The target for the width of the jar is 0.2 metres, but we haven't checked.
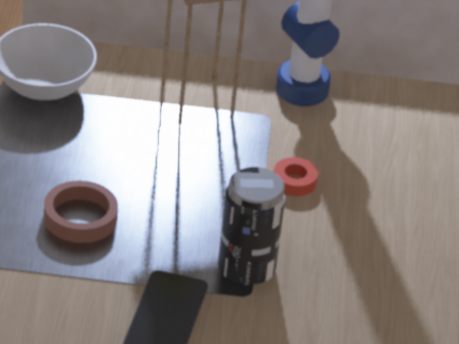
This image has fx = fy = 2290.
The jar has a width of 0.08 metres.
